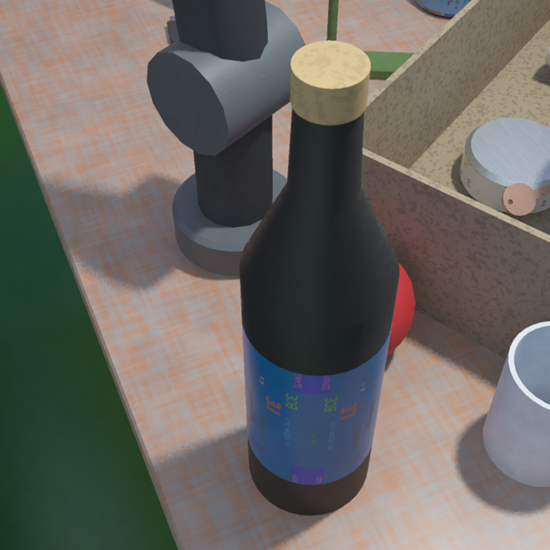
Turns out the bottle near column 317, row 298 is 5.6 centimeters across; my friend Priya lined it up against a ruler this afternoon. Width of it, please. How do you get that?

True size ~ 5.6 cm (as stated)
No estimate is needed, so the answer is 5.6 cm.
